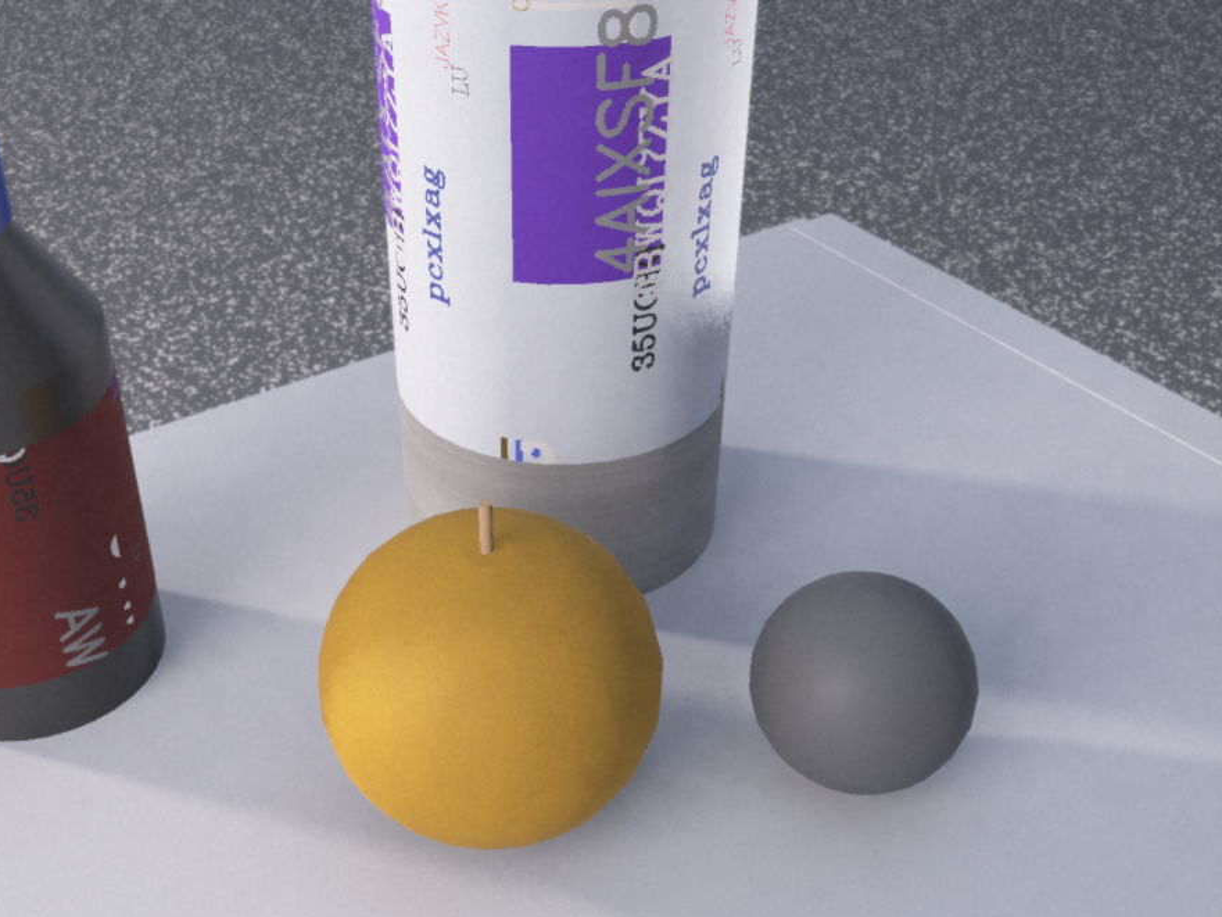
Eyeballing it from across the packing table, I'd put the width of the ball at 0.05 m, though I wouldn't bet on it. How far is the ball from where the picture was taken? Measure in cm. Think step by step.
Real span ~ 4.1 cm
Opposite edges: (783, 602), (944, 763)
Span in pixels = sqrt((944 - 783)**2 + (763 - 602)**2) = 228 px
Focal length ~ 1520 px
Distance from the camera = focal length * real span / span in pixels = 1520 * 4.1 / 228 = 27.3 cm
